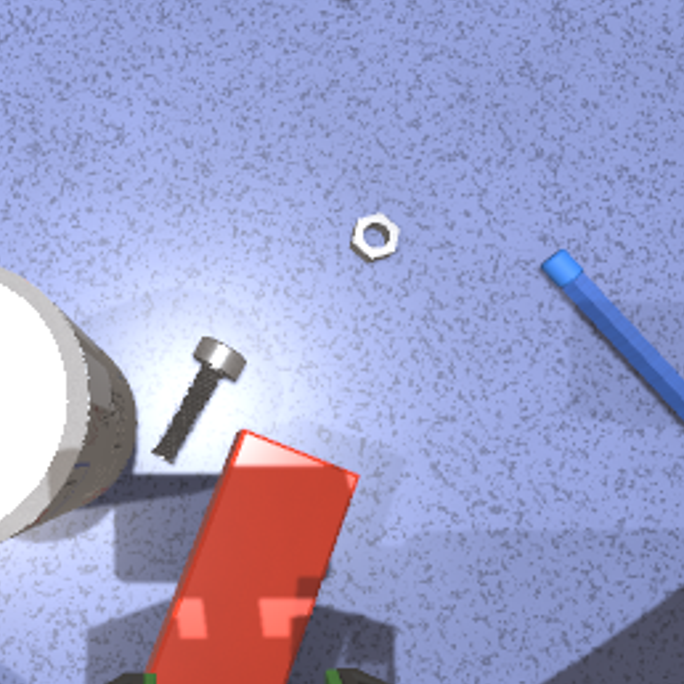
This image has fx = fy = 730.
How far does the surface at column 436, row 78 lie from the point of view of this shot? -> ~0.308 m
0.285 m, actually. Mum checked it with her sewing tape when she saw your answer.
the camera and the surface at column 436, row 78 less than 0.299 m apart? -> Yes
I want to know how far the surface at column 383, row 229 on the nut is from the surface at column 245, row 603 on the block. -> ~0.138 m
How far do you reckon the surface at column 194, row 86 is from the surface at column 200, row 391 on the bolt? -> ~0.117 m
